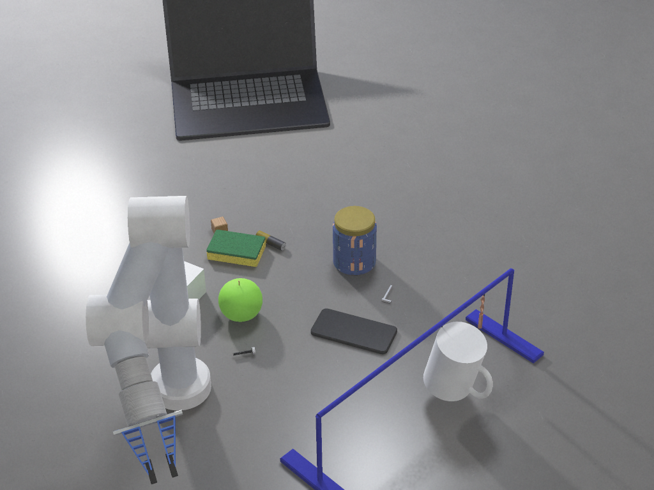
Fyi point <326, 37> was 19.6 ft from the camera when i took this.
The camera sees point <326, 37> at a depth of 19.6 ft.
